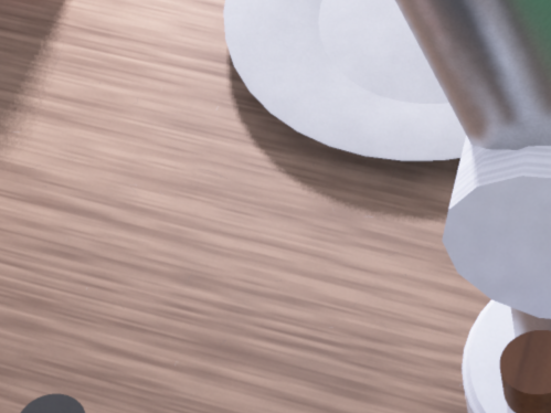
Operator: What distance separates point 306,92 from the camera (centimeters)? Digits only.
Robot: 158
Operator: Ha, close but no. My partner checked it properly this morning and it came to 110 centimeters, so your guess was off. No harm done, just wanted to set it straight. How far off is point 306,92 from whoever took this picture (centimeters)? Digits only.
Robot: 110
